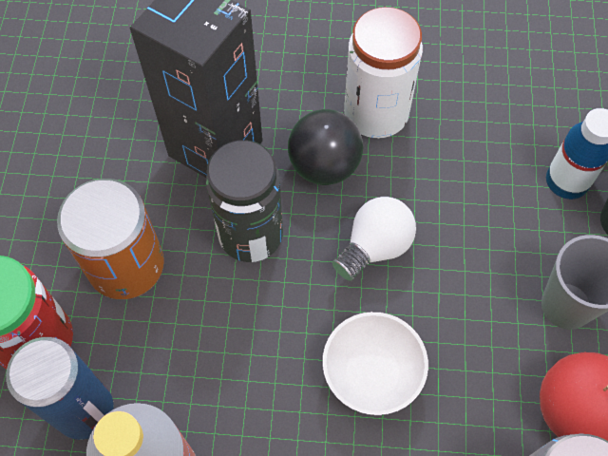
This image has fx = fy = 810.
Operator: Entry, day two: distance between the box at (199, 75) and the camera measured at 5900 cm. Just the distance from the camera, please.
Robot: That 5900 cm doesn't fit this picture. I'd estimate 64.7 cm.
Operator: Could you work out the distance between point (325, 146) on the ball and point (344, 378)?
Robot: 21.4 cm
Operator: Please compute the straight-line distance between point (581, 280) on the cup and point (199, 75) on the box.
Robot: 39.7 cm
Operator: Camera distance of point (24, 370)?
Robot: 60 cm
